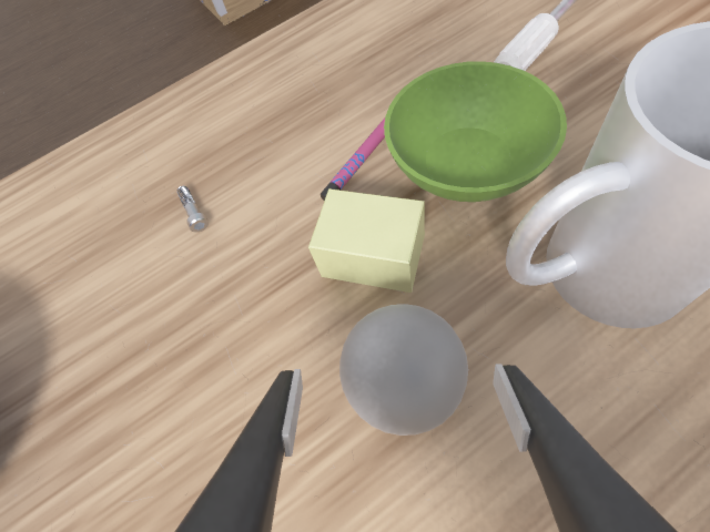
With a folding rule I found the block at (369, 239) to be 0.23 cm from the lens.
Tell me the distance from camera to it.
I think there's been a mix-up: it looks like 0.229m, not 0.23 cm.
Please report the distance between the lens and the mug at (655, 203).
0.152m.
